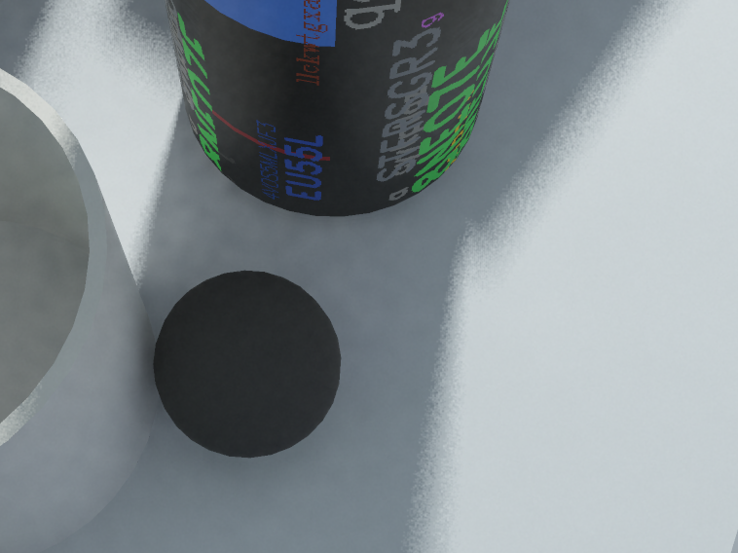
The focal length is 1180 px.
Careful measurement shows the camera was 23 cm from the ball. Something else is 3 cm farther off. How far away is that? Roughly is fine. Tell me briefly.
Going by the figure you gave, it's 26 cm.
